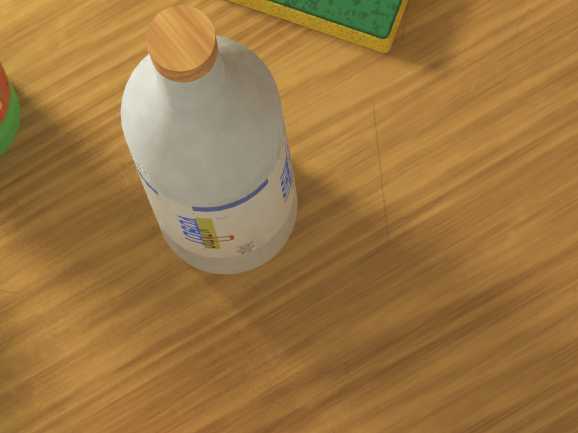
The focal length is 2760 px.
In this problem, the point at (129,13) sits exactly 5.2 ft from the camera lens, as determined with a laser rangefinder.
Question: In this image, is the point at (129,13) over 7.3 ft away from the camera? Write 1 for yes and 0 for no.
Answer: 0

